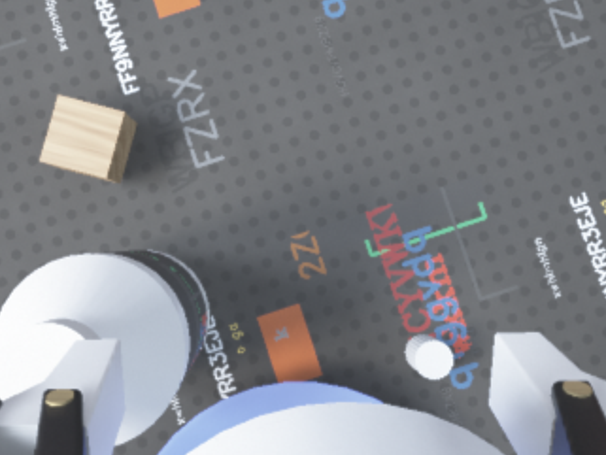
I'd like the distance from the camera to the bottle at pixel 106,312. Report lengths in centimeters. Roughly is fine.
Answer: 22 centimeters
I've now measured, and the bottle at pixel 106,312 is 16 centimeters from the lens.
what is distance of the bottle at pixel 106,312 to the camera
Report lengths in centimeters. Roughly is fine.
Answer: 16 centimeters
